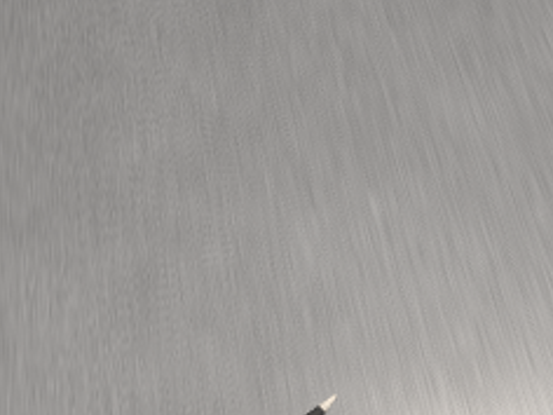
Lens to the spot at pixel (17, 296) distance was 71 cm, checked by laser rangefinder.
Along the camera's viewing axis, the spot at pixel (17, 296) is 71 cm out.
